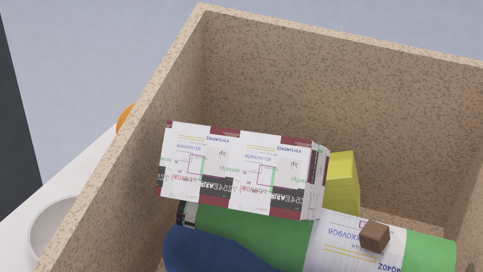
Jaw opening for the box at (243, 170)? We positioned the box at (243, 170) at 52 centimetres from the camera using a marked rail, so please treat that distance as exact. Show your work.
Depth ≈ 52.0 cm, as given
Edge pixels: (236, 209), (249, 131)
Apparent span = √((249 - 236)² + (209 - 131)²) = 79 px
Focal length ≈ 650 px
Actual span = depth · apparent span / focal length = 52.0 · 79 / 650 = 6.3 cm
